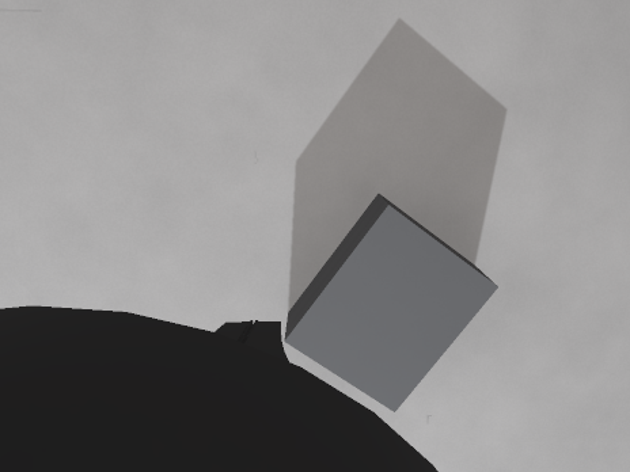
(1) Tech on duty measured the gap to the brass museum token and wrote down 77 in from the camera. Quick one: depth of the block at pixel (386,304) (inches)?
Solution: 7.1
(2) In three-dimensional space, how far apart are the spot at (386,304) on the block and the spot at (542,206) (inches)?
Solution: 3
